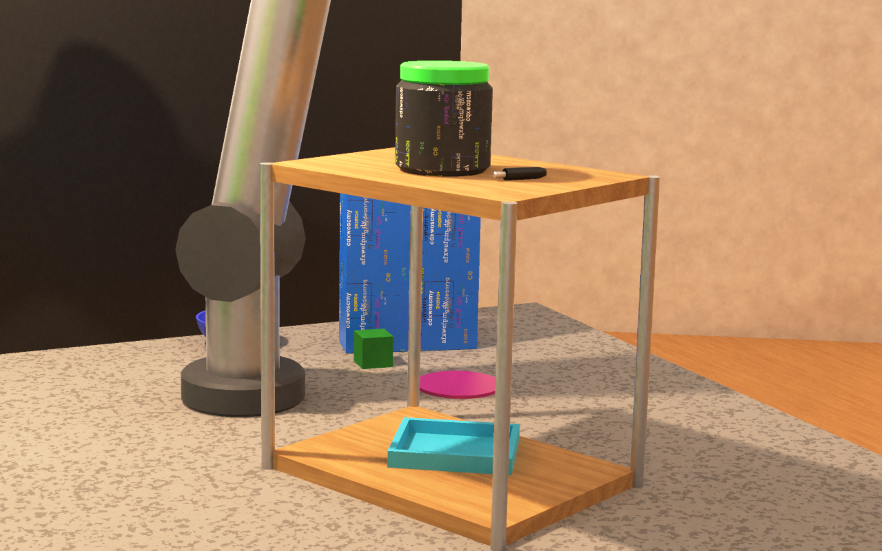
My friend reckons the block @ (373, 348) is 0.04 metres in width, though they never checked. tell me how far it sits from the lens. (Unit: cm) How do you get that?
Physical size ≈ 4.7 cm
Opposite edges: (353, 348), (393, 348)
Apparent size = 393 - 353 = 40 px
Focal length ≈ 1470 px
Distance = focal length * physical size / apparent size = 1470 * 4.7 / 40 = 172.7 cm
